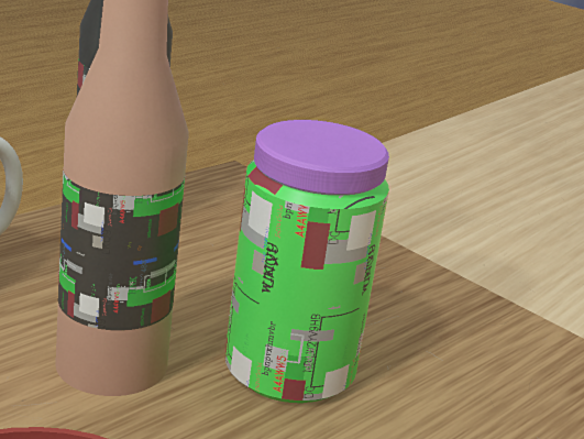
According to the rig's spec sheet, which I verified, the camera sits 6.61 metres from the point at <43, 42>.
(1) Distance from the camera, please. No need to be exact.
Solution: 6.61 metres.
